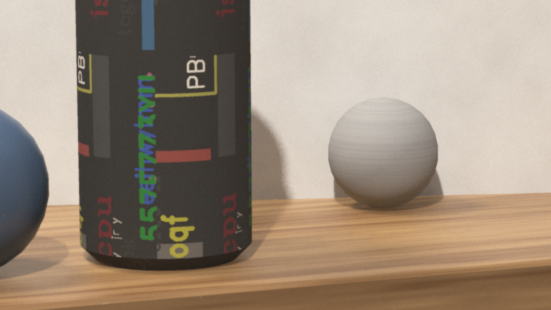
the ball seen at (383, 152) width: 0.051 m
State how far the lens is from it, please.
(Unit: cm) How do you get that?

True span = 5.1 cm (from the question)
Opposite edges: (328, 152), (438, 152)
Span in pixels = 438 - 328 = 110 px
Focal length ≈ 2020 px
Depth = focal length · true span / span in pixels = 2020 · 5.1 / 110 = 93.7 cm
